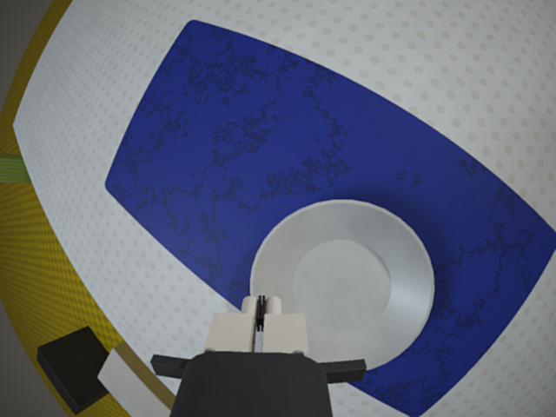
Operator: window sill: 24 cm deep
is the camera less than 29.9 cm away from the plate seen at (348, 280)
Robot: Yes
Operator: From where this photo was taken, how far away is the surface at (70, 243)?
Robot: The depth of the surface at (70, 243) is 37.5 cm.
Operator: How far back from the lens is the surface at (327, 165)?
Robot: The surface at (327, 165) sits 25 cm from the camera.
